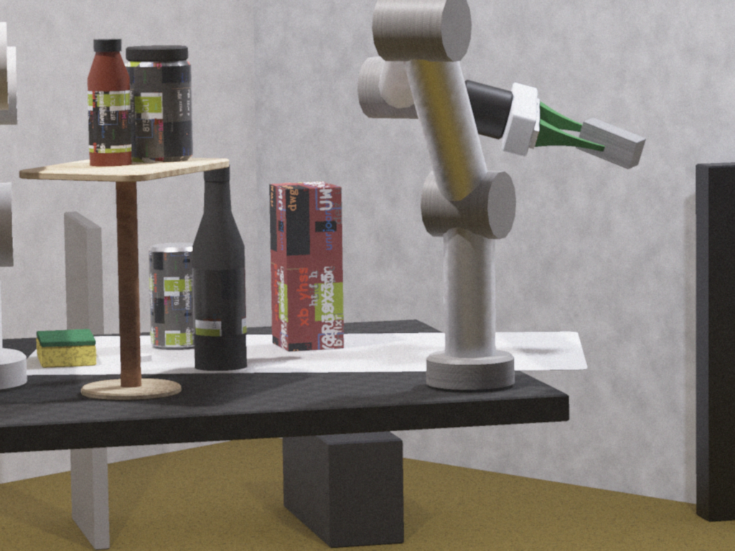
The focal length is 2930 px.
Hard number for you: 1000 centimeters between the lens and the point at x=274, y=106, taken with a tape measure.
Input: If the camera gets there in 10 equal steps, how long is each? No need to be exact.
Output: Going by the figure you gave, it's 100 centimeters.
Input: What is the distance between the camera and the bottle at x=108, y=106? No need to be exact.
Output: The bottle at x=108, y=106 sits 399 centimeters from the camera.
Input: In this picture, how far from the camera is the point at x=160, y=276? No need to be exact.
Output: Seen from the camera, the point at x=160, y=276 lies at a depth of 446 centimeters.
